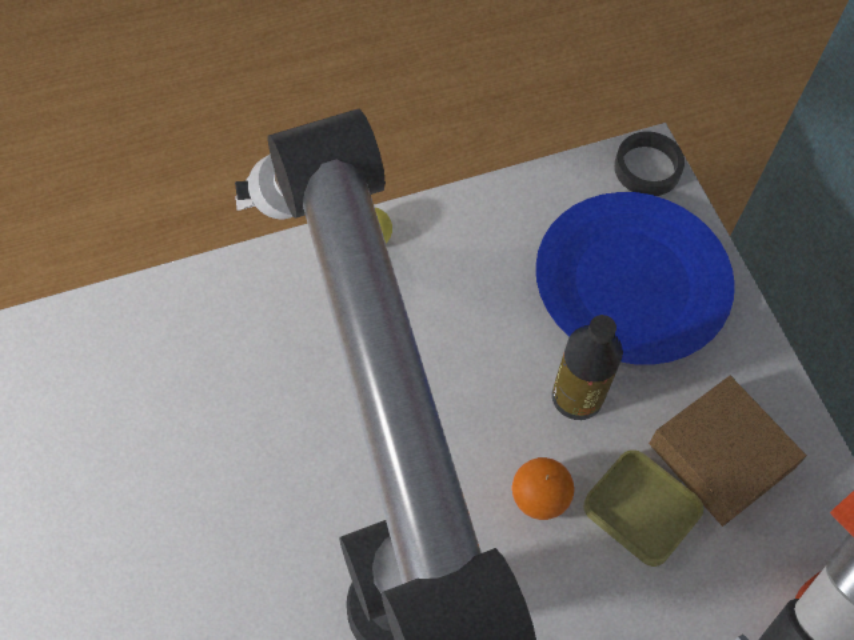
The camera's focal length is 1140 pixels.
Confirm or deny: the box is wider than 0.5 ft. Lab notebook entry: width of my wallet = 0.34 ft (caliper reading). no
